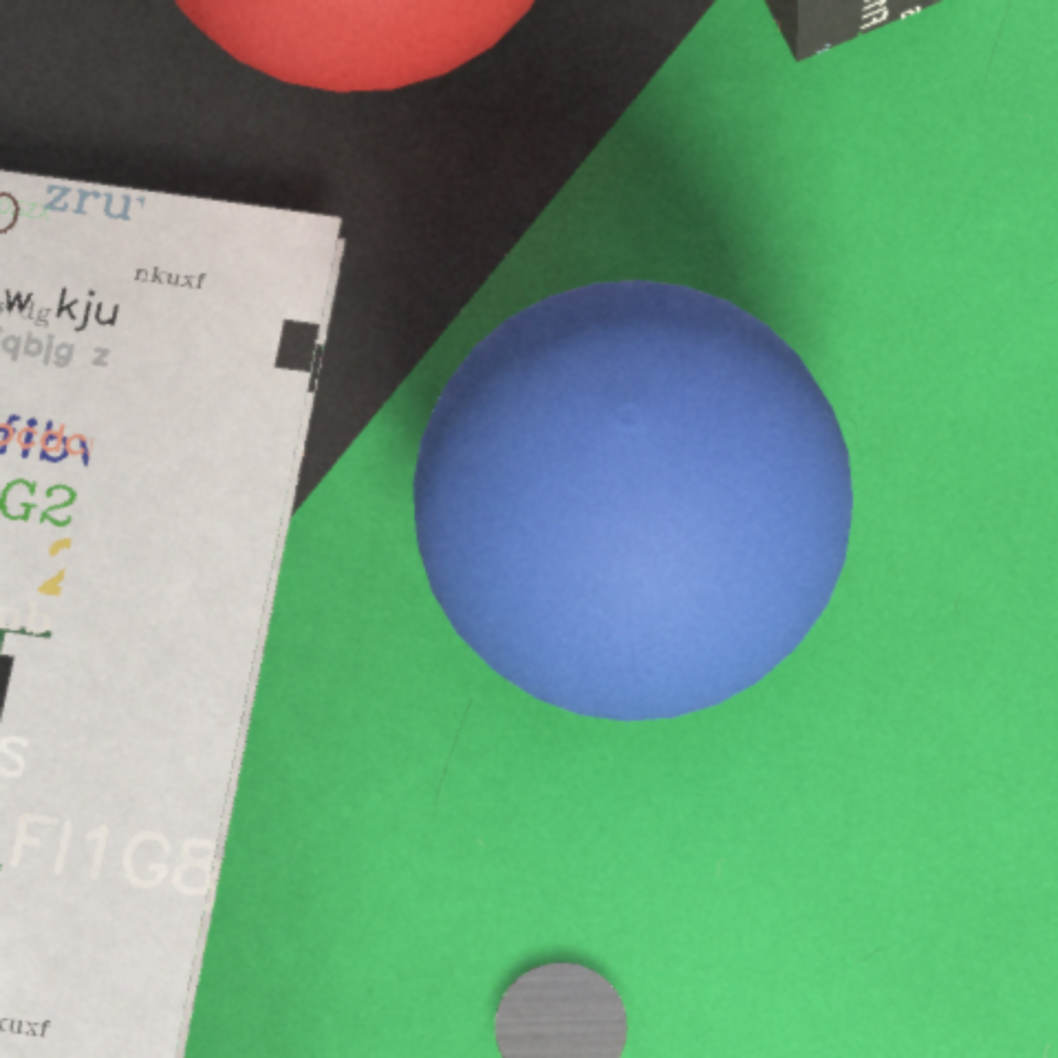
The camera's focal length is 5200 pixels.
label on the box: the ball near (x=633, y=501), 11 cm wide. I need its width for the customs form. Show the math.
Actual span: about 11.0 cm (as stated)
So the width is 11.0 cm.
